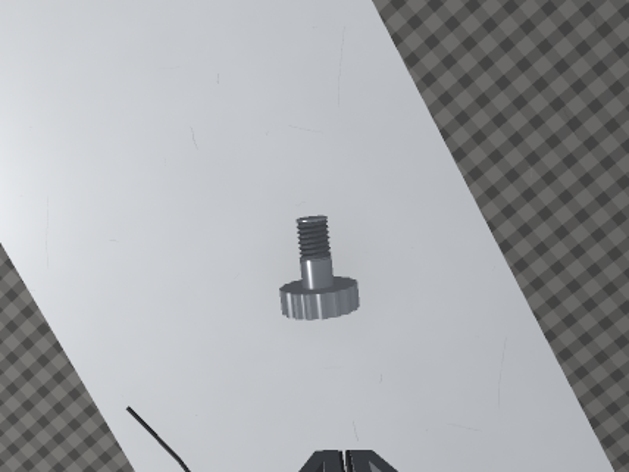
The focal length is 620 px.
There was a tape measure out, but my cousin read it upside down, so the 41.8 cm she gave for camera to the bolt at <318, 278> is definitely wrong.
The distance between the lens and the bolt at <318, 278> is 36.9 cm.
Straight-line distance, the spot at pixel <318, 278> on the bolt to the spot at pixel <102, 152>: 16.4 cm.
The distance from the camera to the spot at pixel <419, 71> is 38.1 cm.
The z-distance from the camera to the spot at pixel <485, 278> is 39.8 cm.
